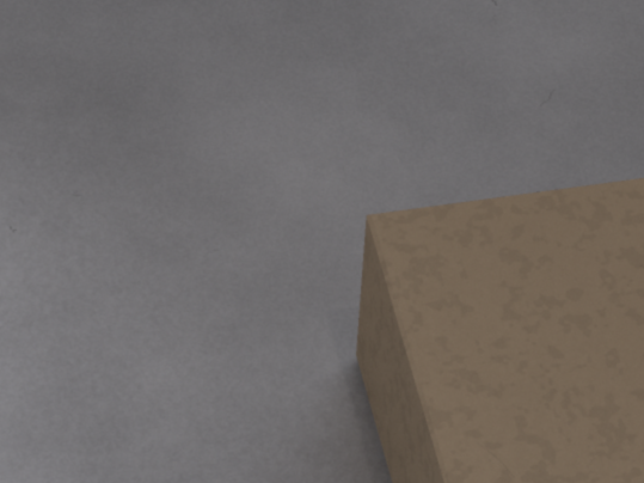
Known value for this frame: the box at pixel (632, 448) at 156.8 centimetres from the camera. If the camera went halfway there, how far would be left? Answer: 78.4 centimetres
